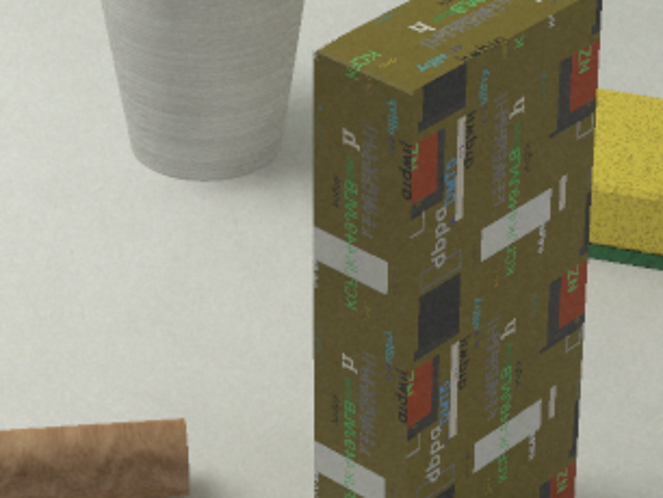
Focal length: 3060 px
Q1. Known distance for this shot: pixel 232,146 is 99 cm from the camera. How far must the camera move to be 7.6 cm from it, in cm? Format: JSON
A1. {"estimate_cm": 91.4}

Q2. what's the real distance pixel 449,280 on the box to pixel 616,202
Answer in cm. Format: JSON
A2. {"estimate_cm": 19.5}

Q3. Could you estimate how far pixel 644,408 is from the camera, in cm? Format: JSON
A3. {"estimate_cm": 89.1}

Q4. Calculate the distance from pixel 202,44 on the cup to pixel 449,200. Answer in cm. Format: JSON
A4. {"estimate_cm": 23.2}

